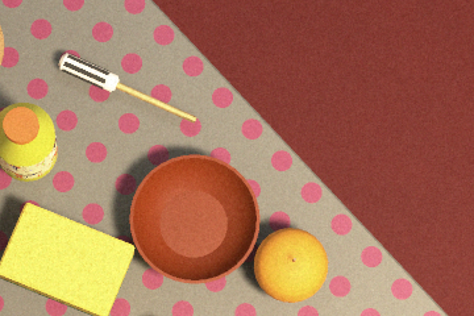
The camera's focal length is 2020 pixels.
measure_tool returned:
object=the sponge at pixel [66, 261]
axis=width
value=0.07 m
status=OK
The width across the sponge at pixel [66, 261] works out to 0.07 m.
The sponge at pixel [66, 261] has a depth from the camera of 1.8 m.
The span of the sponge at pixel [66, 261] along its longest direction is 0.11 m.
